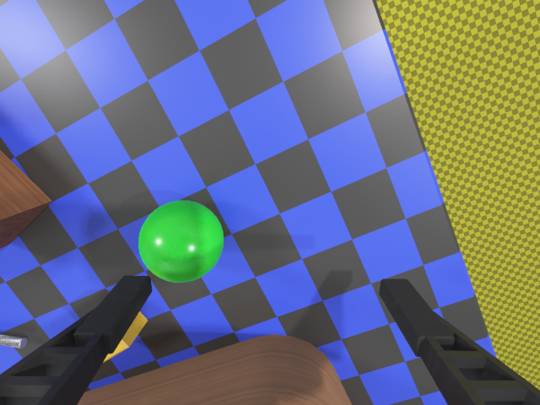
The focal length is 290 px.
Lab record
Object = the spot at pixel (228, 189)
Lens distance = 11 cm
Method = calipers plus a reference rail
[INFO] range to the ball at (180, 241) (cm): 9
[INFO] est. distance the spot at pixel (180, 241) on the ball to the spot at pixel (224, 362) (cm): 6
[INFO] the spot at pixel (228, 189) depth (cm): 11
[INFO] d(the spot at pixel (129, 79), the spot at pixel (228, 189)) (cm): 5
